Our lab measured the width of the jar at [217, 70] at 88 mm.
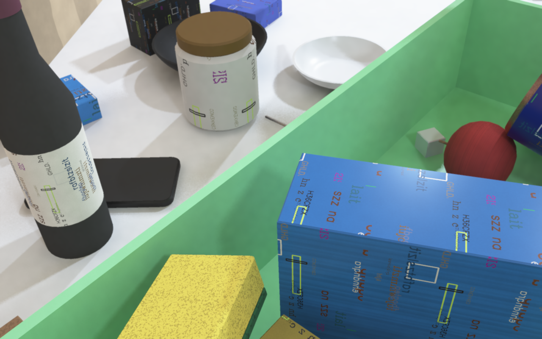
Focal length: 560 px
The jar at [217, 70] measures 88 mm across.
